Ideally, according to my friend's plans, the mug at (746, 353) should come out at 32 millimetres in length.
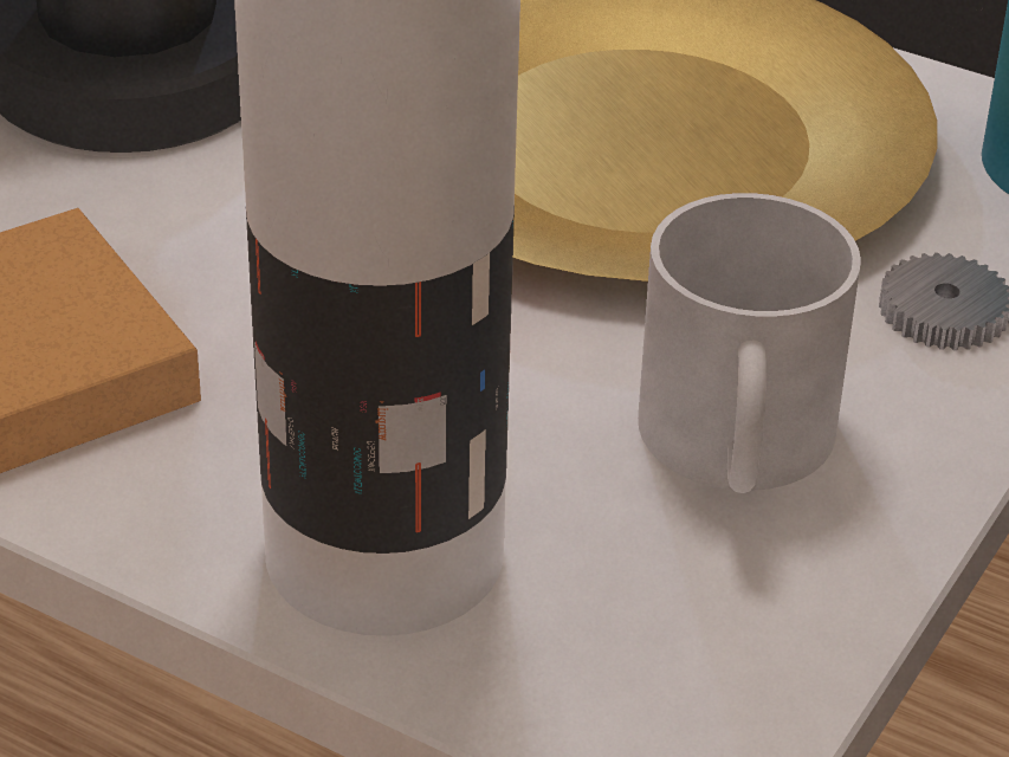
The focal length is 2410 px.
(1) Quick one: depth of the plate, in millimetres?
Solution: 1106
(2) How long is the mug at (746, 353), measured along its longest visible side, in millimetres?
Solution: 113
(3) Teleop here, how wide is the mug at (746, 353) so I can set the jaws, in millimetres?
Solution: 75
